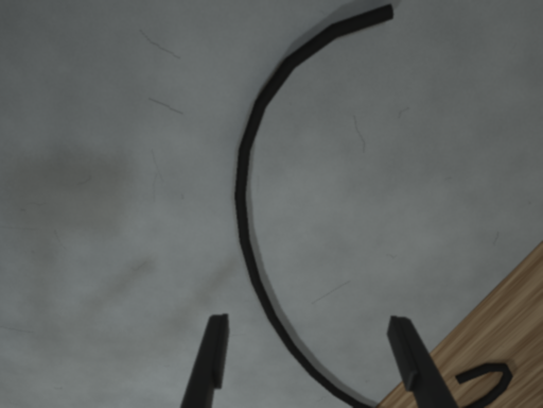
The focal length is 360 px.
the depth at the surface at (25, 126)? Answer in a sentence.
In camera coordinates, the surface at (25, 126) has a depth of 18.8 cm.
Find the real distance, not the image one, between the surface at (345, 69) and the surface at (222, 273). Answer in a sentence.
Measured point to point, the surface at (345, 69) and the surface at (222, 273) are 14.1 cm apart.
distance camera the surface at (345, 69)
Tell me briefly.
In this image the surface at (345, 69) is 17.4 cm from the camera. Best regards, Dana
The depth at the surface at (345, 69) is 17.4 cm.
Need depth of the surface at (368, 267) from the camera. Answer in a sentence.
The range from the camera to the surface at (368, 267) is 23.1 cm.
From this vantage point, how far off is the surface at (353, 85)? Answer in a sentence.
The surface at (353, 85) has a depth from the camera of 17.8 cm.
